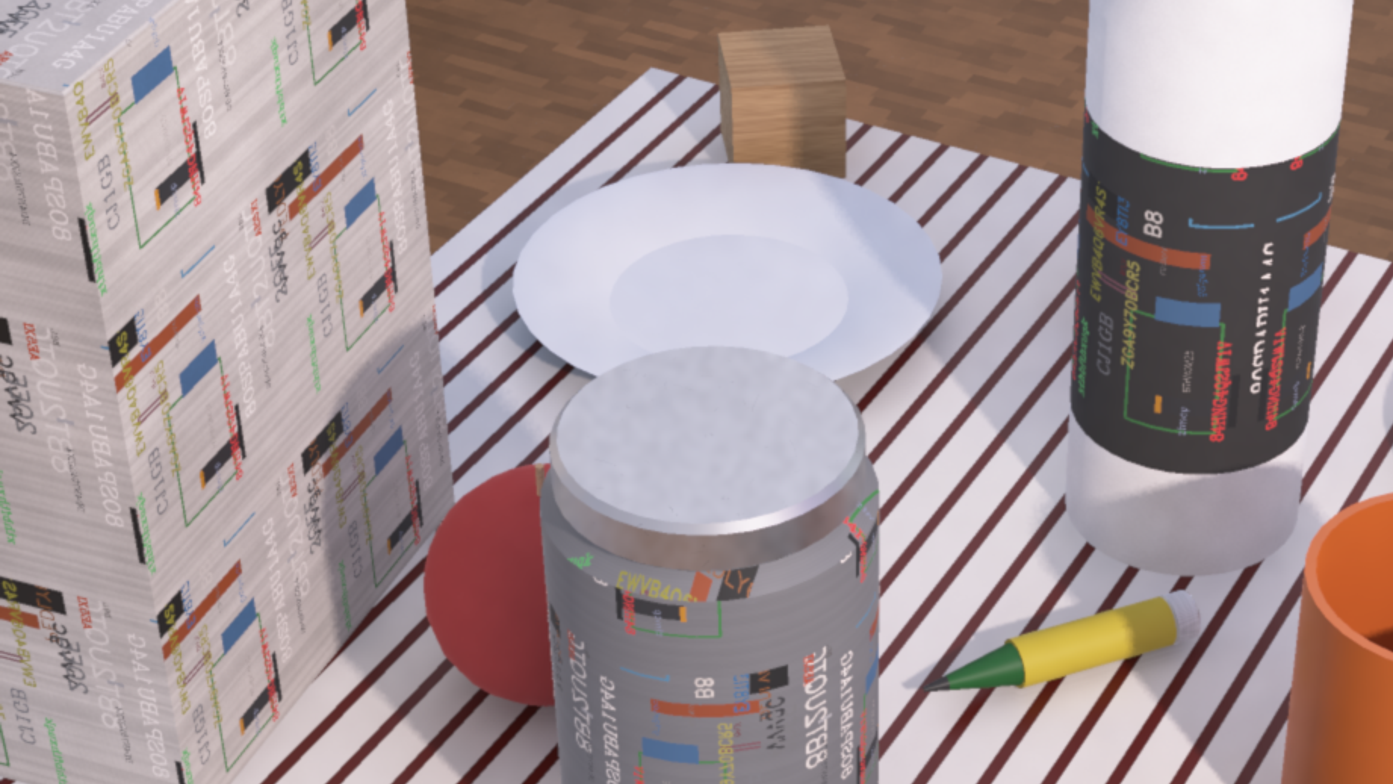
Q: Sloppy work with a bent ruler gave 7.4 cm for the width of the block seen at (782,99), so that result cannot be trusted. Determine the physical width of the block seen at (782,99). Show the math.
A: Distance: about 111.0 cm
Opposite edges: (720, 102), (844, 102)
Apparent size = 844 - 720 = 124 px
Focal length: about 2980 px
Real size = distance * apparent size / focal length = 111.0 * 124 / 2980 = 4.6 cm
